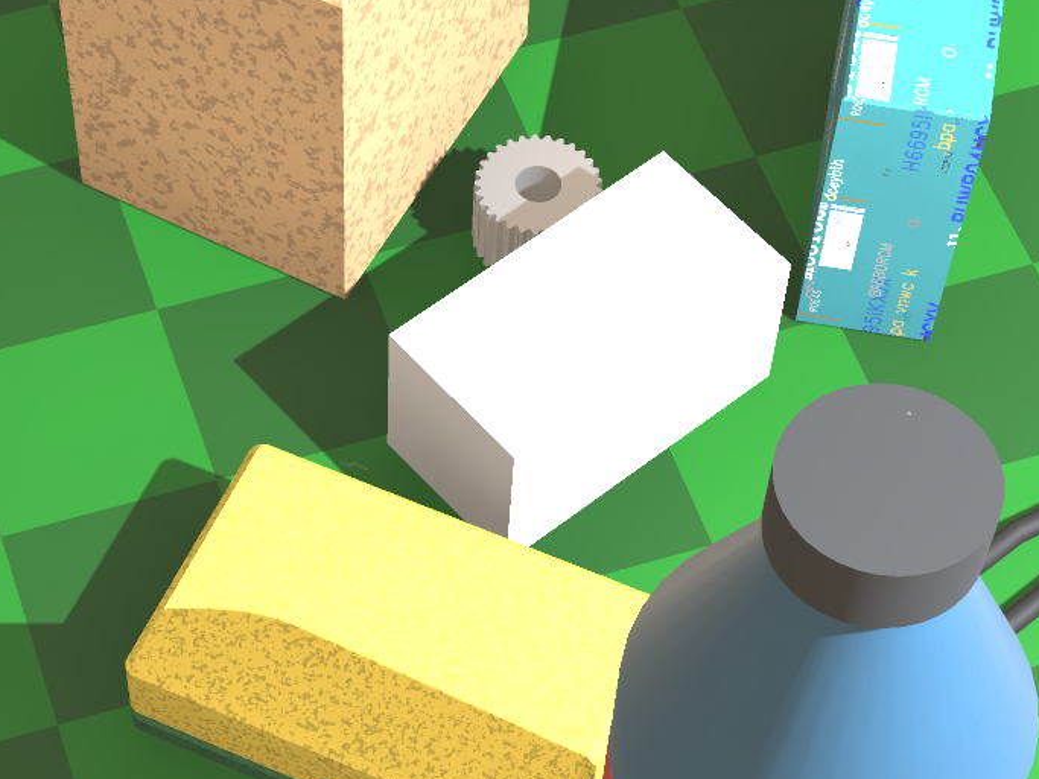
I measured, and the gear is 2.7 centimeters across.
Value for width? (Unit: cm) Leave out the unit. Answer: 2.7
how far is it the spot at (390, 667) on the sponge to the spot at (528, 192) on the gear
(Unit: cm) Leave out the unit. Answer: 13.1
